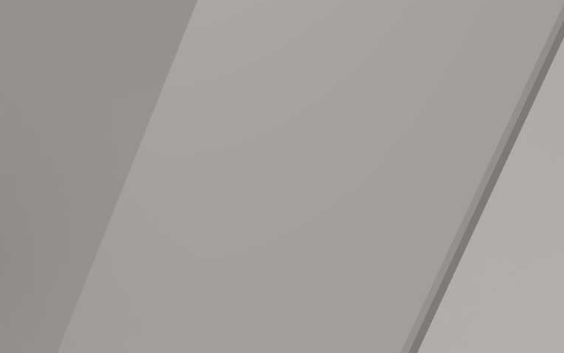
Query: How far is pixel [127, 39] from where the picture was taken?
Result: Roughly 439 mm.
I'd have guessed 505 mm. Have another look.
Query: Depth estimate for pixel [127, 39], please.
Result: Roughly 439 mm.
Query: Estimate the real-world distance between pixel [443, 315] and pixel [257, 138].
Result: Roughly 116 mm.
